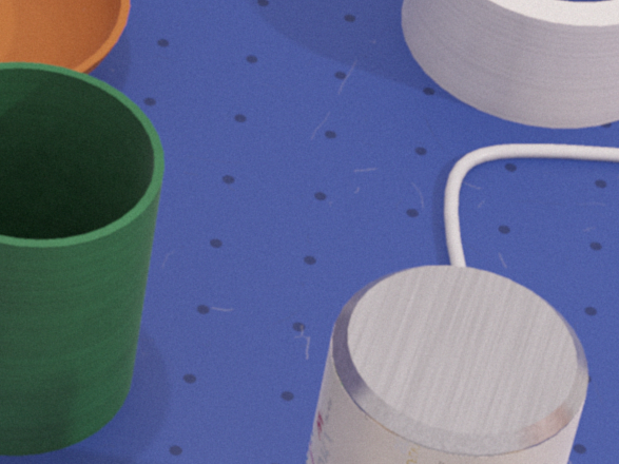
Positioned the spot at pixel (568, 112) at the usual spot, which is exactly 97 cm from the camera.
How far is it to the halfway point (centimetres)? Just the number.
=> 48.5
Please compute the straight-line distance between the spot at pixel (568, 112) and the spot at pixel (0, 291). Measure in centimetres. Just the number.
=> 21.1
